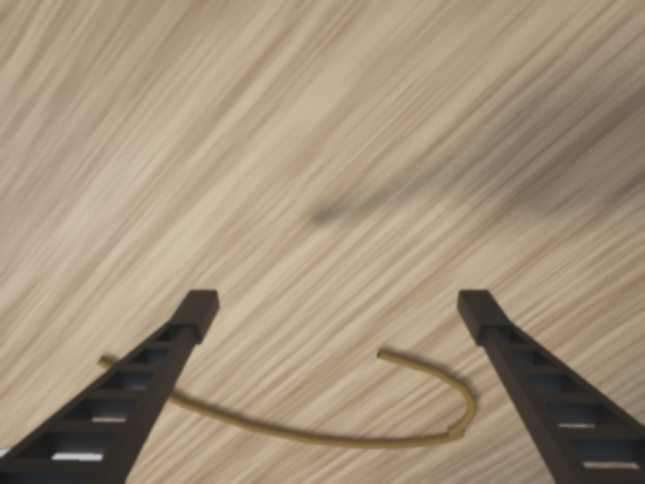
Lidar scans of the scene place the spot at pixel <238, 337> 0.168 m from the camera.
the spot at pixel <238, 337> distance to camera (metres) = 0.168
